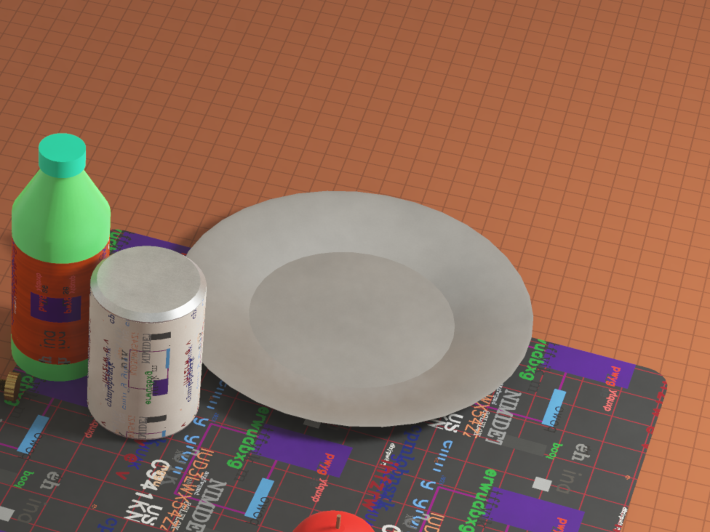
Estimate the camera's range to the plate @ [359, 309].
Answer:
1.85 meters.
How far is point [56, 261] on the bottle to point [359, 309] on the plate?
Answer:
0.24 meters.
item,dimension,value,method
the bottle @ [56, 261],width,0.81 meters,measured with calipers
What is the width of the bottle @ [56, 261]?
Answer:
That 0.81 meters doesn't fit this picture. I'd estimate 0.06 meters.
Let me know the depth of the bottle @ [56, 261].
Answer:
1.72 meters.
